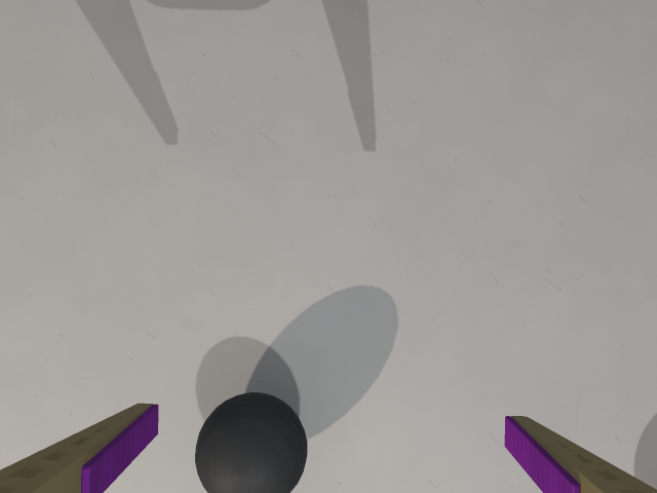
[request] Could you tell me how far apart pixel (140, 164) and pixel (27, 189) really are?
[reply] Roughly 2.7 inches
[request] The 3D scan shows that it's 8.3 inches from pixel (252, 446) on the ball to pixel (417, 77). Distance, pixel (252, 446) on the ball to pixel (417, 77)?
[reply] 8.3 inches
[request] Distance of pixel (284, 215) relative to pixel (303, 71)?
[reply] Roughly 3.2 inches
